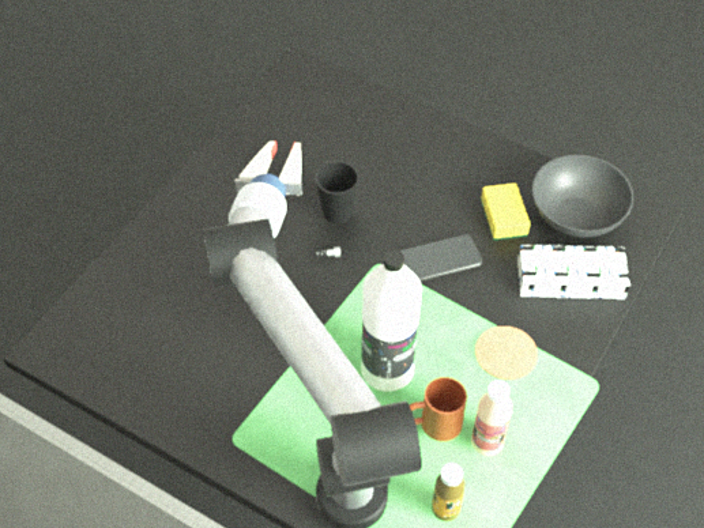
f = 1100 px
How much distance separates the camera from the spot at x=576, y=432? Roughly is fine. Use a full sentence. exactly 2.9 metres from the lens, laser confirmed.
The camera sees the spot at x=576, y=432 at a depth of 2.9 metres.
